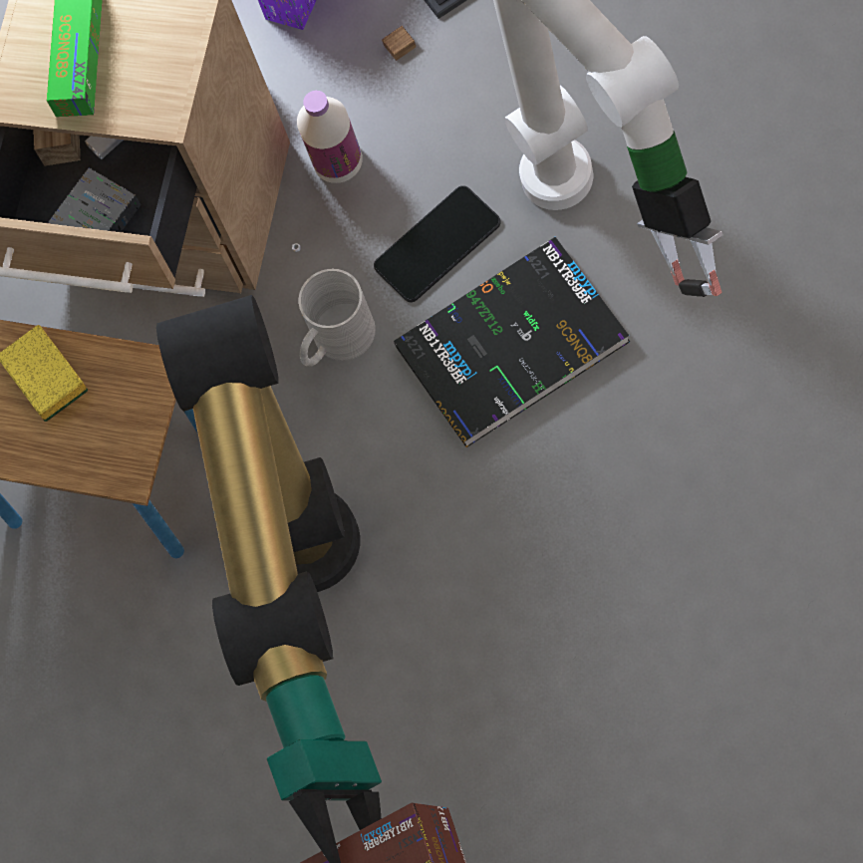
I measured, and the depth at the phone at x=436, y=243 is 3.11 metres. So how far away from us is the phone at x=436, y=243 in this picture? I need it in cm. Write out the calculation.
Distance from the camera = 311.0 cm (from the question)
There's nothing to calculate: the depth is 311.0 cm.
